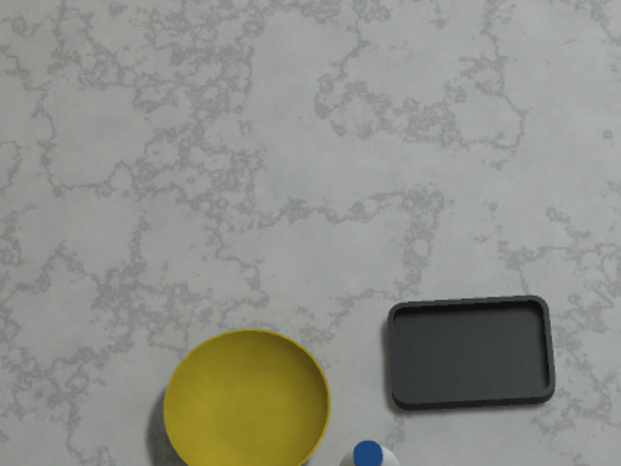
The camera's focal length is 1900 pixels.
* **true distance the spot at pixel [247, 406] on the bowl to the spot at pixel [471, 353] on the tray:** 26 cm
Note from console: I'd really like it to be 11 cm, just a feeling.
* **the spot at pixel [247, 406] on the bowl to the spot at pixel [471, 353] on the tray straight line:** 26 cm
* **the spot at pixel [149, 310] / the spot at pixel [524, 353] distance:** 43 cm
